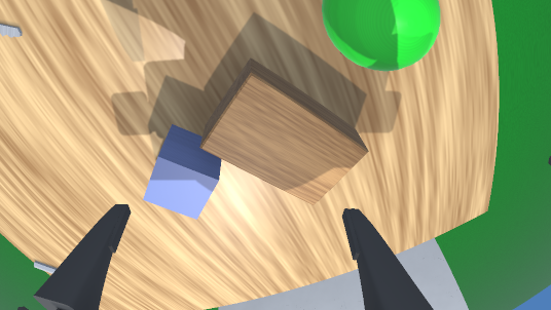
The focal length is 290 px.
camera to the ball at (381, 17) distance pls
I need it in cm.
The camera is 9.7 centimeters from the ball at (381, 17).
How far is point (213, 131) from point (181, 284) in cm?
21.6 centimeters
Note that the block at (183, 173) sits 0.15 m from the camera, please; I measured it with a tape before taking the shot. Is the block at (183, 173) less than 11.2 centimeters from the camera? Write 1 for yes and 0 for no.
0
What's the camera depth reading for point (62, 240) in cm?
The camera is 23 centimeters from point (62, 240).
